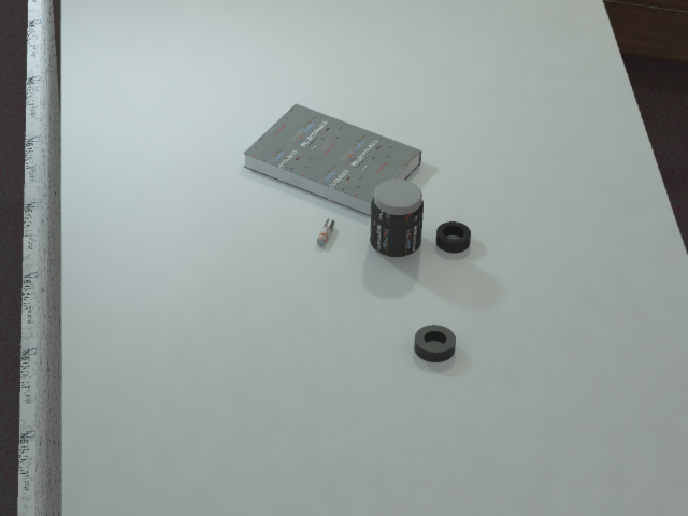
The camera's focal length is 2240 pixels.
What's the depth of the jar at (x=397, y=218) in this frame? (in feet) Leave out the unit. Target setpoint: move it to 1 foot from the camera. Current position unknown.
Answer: 11
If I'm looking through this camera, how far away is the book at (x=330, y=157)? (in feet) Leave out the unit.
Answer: 11
